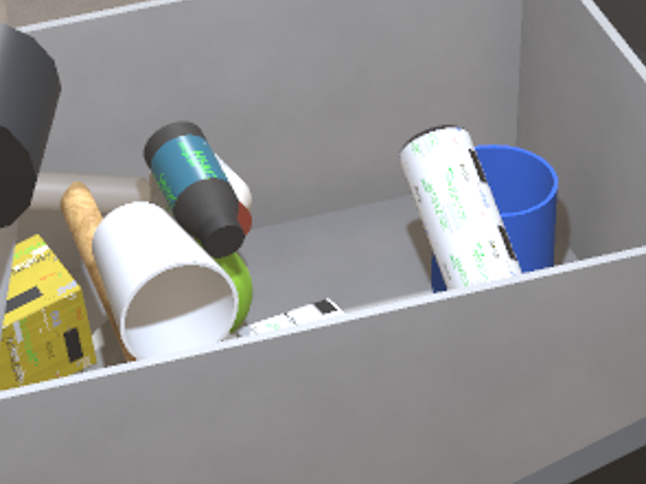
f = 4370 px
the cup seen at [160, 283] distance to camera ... 3.01 m.
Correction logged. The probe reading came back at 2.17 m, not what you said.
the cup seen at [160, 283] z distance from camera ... 2.17 m.
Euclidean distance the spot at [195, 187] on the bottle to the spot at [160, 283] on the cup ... 0.05 m.
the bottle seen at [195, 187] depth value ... 2.18 m.
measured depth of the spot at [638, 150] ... 2.23 m.
